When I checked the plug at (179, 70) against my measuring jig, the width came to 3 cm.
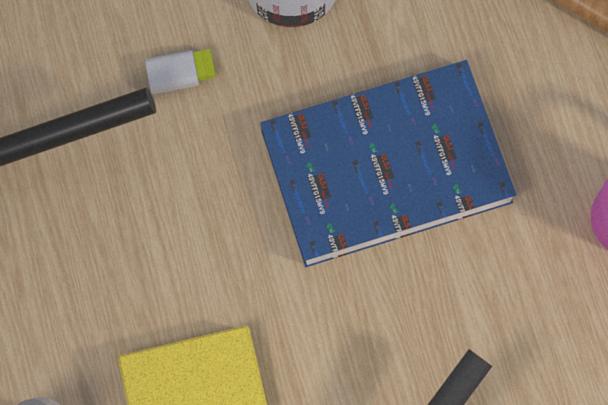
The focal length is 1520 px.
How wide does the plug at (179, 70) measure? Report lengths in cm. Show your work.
True size = 3.0 cm (as stated)
Answer: 3.0 cm
